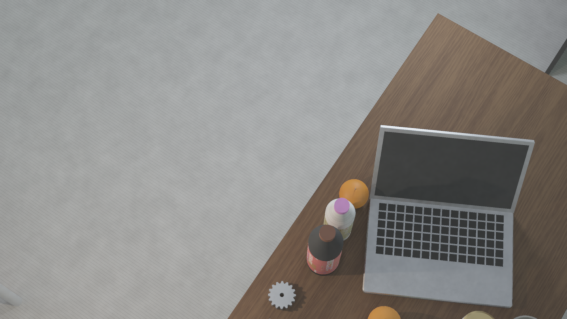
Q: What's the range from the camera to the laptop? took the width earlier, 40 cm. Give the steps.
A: Real span ≈ 40.0 cm (from the question)
Edge pixels: (368, 208), (513, 223)
Span in pixels = √((513 - 368)² + (223 - 208)²) = 146 px
Focal length ≈ 840 px
Distance = focal length · real span / span in pixels = 840 · 40.0 / 146 = 230.1 cm
